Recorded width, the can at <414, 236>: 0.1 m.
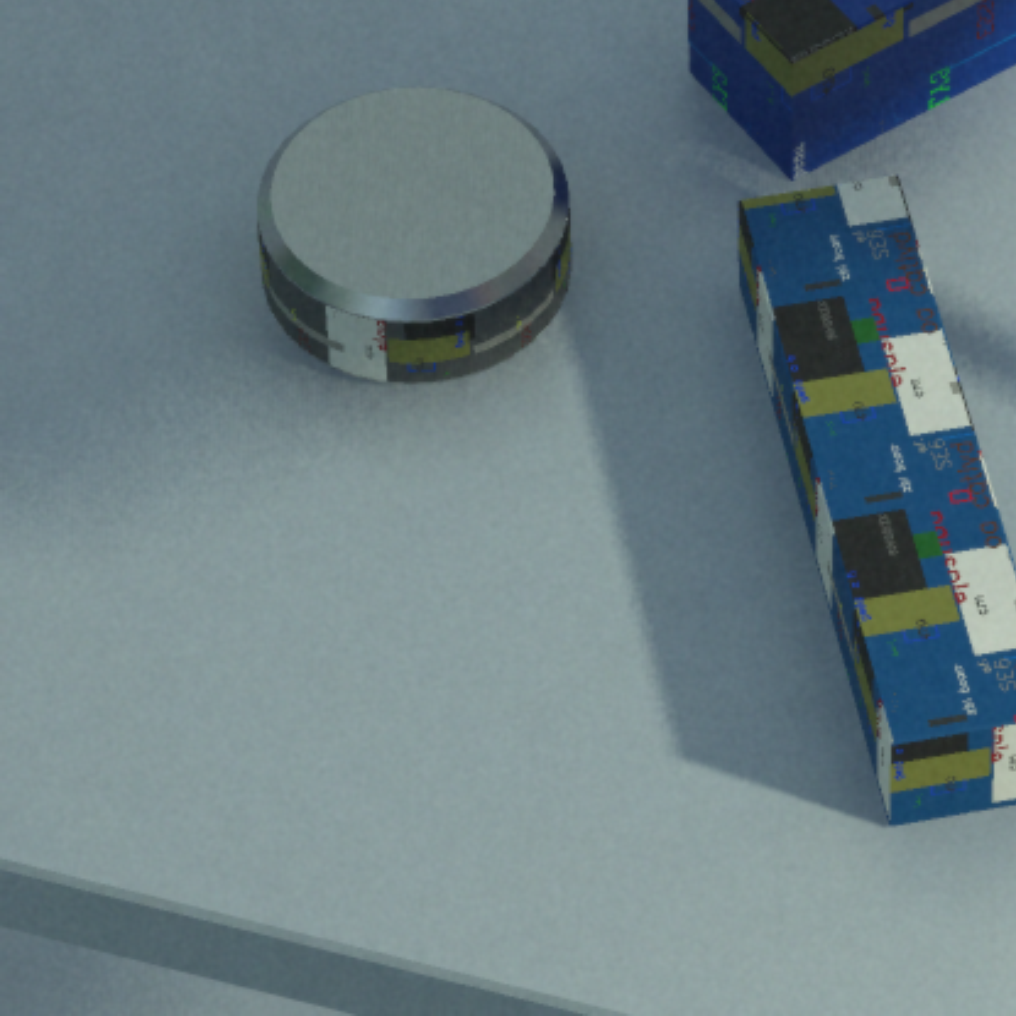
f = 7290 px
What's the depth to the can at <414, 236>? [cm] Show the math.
True span = 10.0 cm (your figure)
Edges: (261, 241), (569, 229)
Span in pixels = sqrt((569 - 261)^2 + (241 - 229)^2) = 308 px
Distance from the camera = focal length * true span / span in pixels = 7290 * 10.0 / 308 = 236.7 cm
